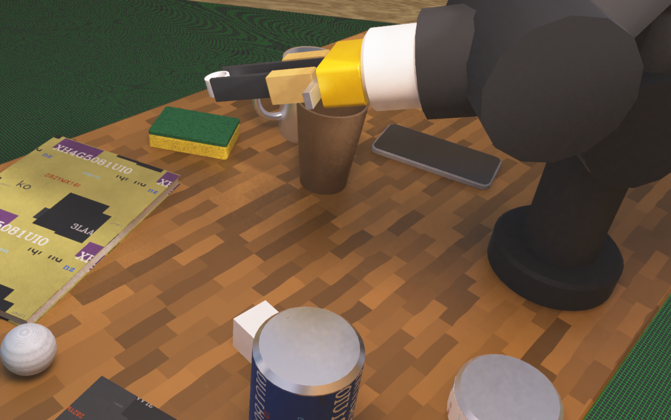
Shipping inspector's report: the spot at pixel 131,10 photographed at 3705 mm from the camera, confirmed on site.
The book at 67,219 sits 769 mm from the camera.
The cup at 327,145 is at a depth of 829 mm.
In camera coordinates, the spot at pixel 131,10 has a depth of 3705 mm.
